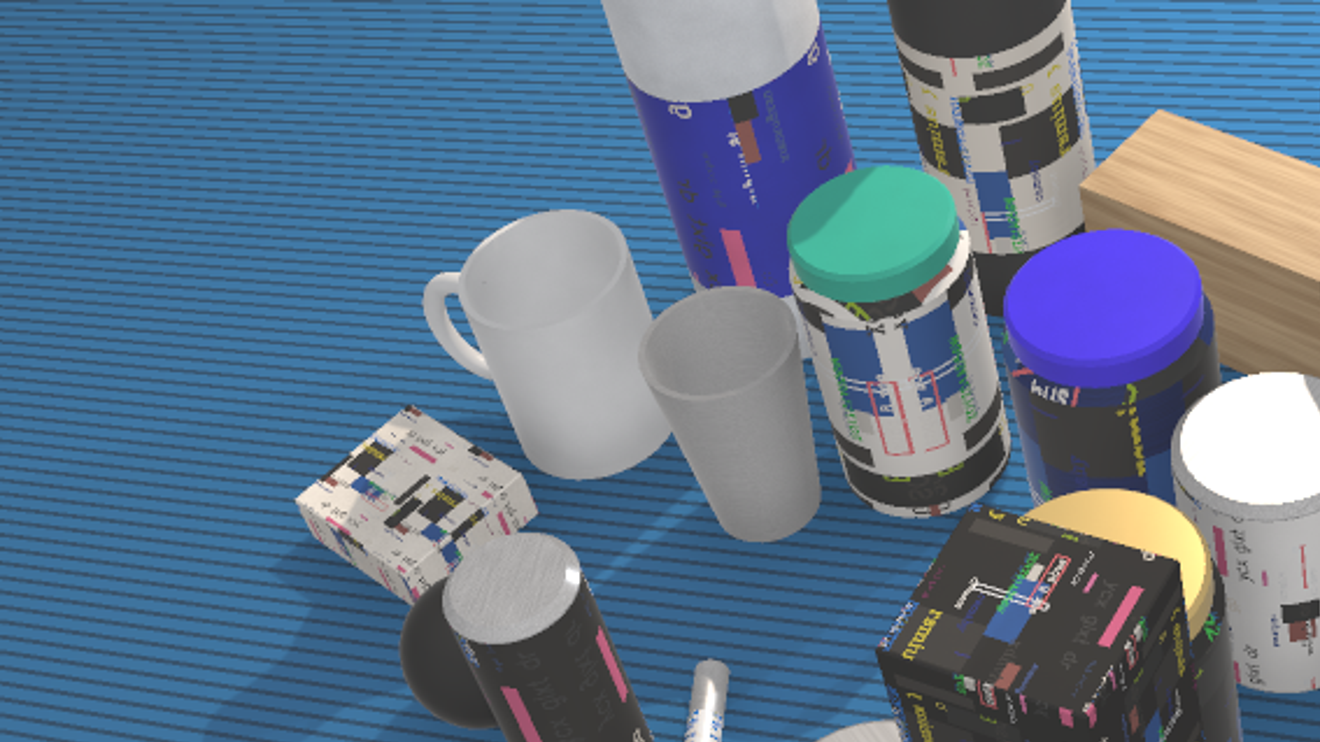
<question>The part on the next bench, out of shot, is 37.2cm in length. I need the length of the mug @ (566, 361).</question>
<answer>roughly 12.1cm</answer>
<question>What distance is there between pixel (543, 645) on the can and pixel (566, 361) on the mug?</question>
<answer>roughly 20.9cm</answer>
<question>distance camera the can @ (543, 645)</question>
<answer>roughly 87.6cm</answer>
